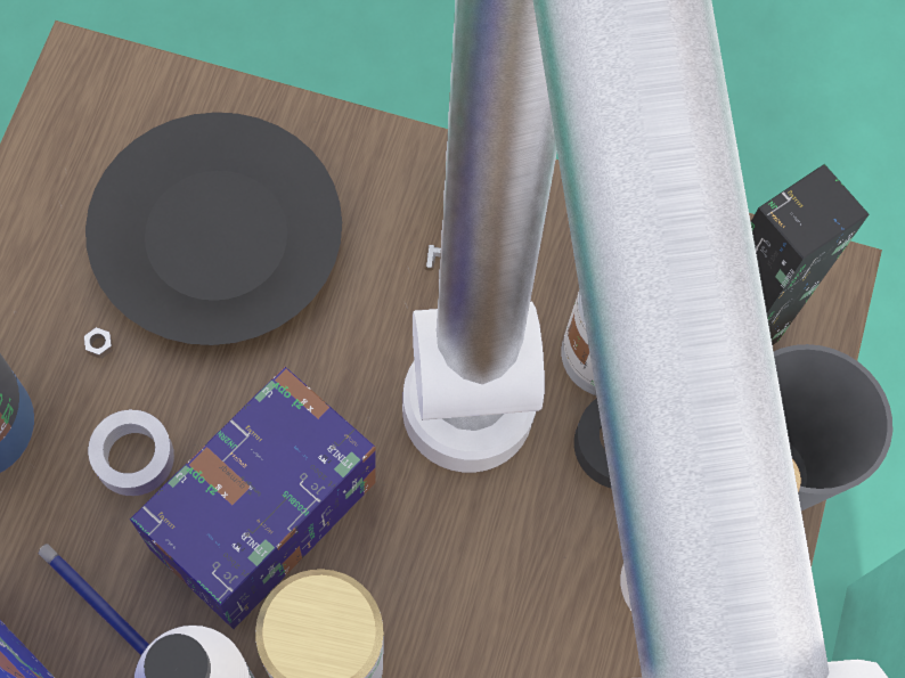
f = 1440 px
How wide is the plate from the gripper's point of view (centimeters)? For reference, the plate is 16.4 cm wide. 16.4 cm
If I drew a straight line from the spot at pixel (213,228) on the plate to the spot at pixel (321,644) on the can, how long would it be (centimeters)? 32.4 cm
